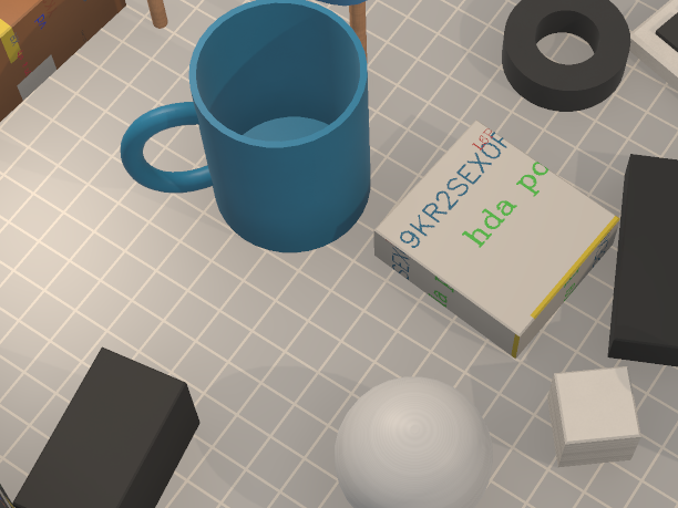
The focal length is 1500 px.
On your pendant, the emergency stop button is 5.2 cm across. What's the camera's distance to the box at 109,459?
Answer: 61.2 cm
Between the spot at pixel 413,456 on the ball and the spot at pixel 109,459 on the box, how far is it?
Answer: 12.5 cm
